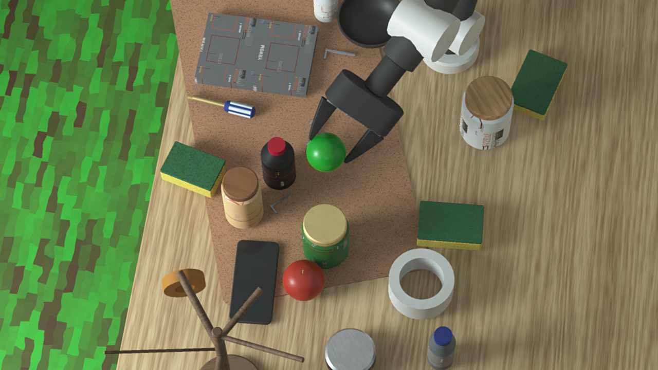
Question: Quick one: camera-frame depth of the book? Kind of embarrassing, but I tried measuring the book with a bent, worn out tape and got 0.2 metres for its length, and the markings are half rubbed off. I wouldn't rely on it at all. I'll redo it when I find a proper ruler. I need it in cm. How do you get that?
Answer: Actual span ~ 20.5 cm
Edge pixels: (201, 47), (312, 62)
Span in the image = sqrt((312 - 201)**2 + (62 - 47)**2) = 112 px
Focal length ~ 1740 px
Distance from the camera = focal length * actual span / span in the image = 1740 * 20.5 / 112 = 318.5 cm
